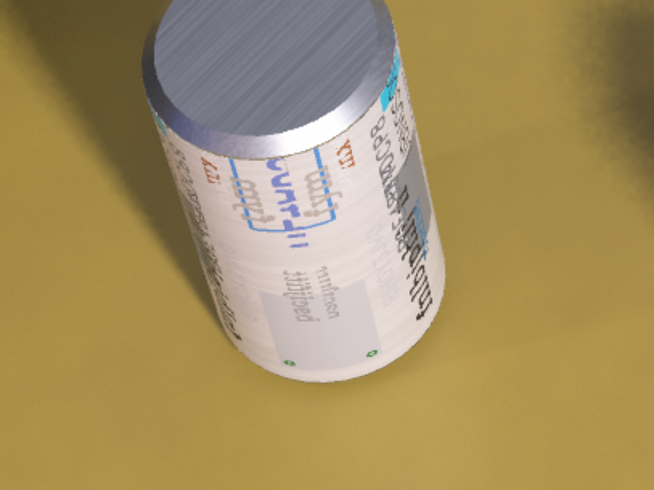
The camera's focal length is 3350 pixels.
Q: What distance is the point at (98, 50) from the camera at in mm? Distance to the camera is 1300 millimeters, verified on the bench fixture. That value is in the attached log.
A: 1300
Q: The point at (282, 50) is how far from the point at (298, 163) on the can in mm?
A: 39
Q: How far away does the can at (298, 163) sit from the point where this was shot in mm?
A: 1082
